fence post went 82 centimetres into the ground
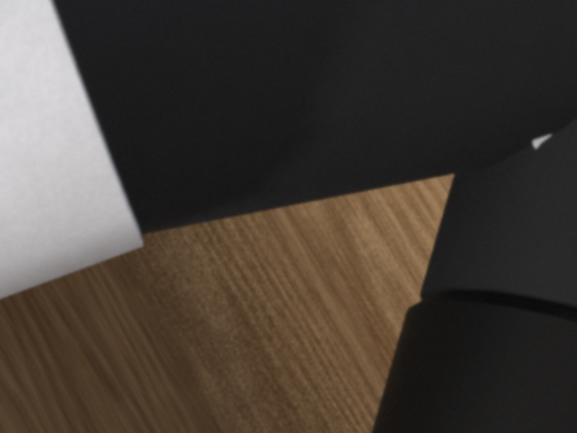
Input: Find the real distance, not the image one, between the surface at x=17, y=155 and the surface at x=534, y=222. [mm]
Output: 105
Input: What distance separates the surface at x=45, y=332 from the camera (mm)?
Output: 555
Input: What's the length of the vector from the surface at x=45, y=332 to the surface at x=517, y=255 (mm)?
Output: 215
